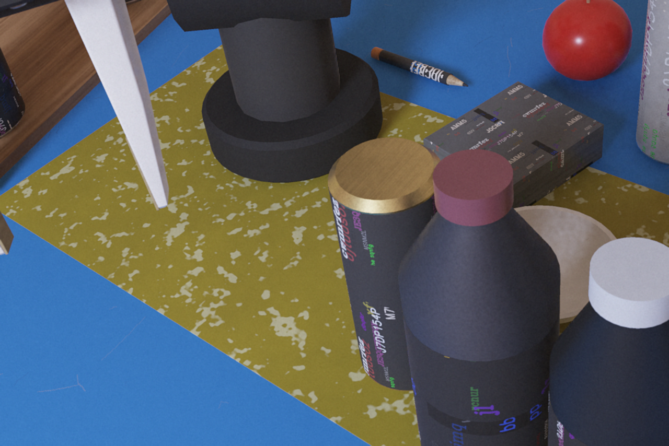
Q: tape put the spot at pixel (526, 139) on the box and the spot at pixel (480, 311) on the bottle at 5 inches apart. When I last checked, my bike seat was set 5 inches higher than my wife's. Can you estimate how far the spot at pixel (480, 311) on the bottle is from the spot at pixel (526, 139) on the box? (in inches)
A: 5 inches
